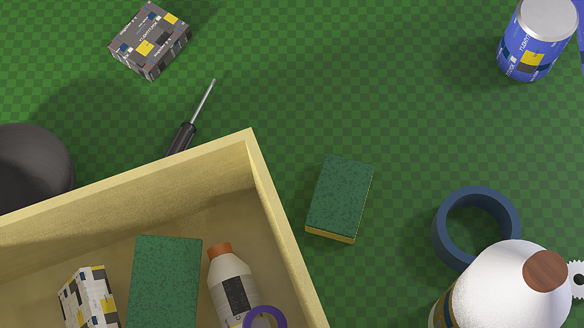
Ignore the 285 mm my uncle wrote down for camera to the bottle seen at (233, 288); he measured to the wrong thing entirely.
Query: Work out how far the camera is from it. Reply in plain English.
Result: 797 mm or so.
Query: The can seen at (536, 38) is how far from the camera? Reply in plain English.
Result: Roughly 841 mm from the viewpoint.
